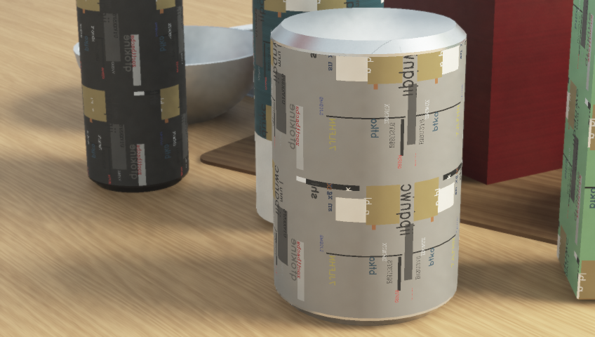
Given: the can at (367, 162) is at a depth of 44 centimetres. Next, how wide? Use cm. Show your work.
Distance = 44.0 cm (as stated)
Edge pixels: (272, 166), (461, 166)
Size in the image = 461 - 272 = 189 px
Focal length ≈ 1150 px
True size = distance · size in the image / focal length = 44.0 · 189 / 1150 = 7.2 cm
